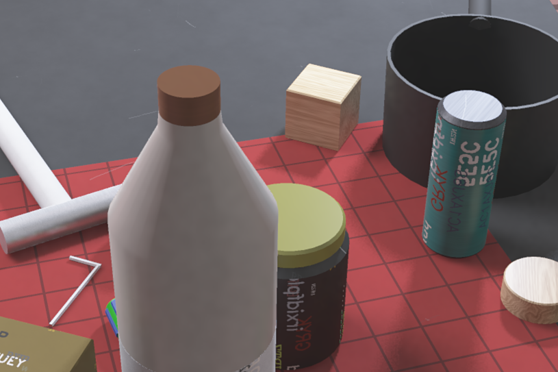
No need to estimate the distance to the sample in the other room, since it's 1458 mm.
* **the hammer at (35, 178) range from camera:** 950 mm.
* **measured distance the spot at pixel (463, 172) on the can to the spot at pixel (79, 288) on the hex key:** 311 mm.
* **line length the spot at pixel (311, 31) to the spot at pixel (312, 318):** 520 mm.
